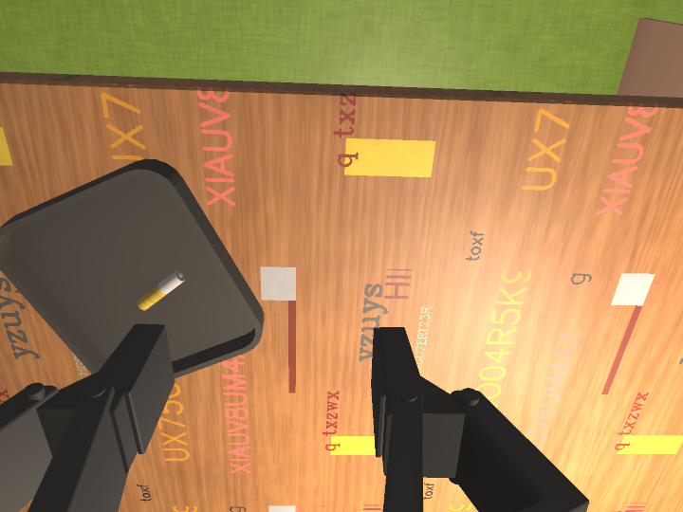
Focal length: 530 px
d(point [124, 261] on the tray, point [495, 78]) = 87.8 cm
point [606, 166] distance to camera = 39.1 cm
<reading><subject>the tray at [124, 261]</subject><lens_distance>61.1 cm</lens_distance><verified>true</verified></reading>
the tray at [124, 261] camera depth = 61.1 cm
